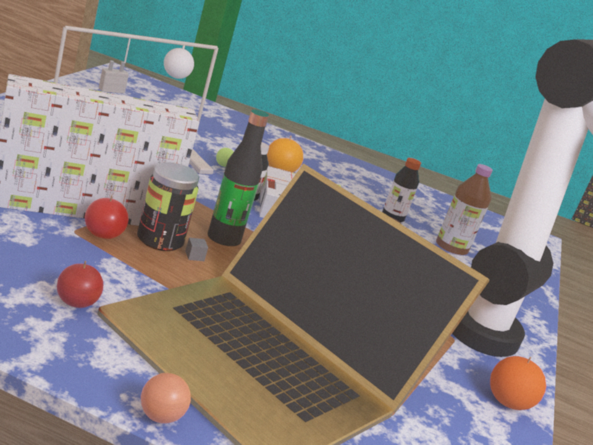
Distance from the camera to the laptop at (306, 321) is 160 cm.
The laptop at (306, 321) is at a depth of 160 cm.
